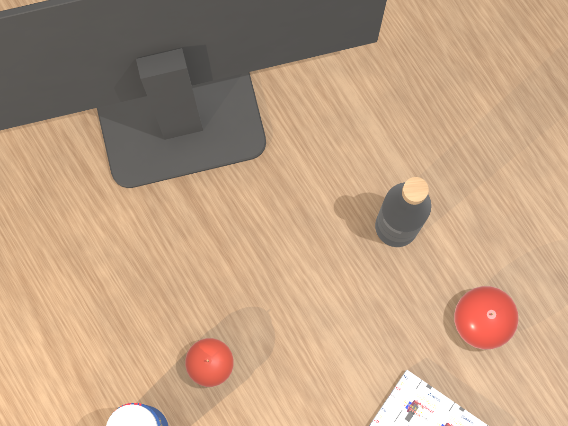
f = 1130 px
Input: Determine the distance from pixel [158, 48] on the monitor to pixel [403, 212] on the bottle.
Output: 36 centimetres
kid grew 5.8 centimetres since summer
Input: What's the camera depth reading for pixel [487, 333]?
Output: 146 centimetres
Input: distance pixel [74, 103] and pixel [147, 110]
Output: 18 centimetres
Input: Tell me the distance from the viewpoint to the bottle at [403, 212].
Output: 139 centimetres
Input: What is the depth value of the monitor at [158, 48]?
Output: 131 centimetres
